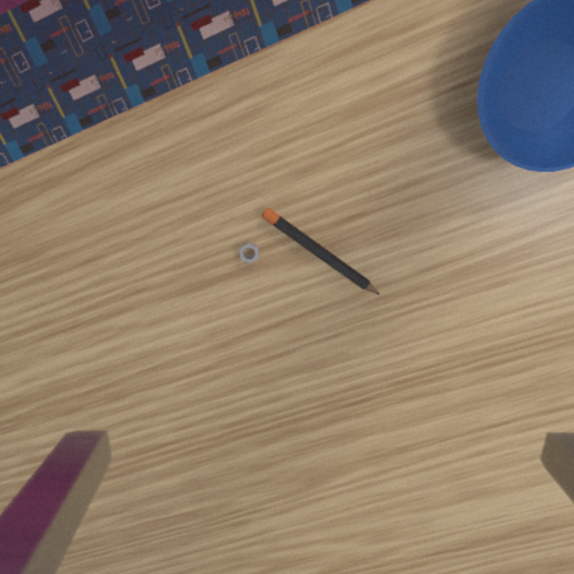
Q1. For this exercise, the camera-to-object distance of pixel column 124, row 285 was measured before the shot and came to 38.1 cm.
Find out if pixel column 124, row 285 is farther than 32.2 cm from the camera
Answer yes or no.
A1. yes

